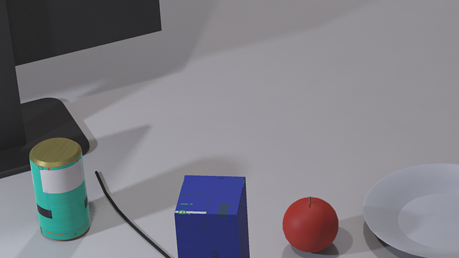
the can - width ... 6 centimeters
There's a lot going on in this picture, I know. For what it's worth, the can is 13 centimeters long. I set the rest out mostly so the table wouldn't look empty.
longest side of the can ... 13 centimeters
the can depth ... 176 centimeters
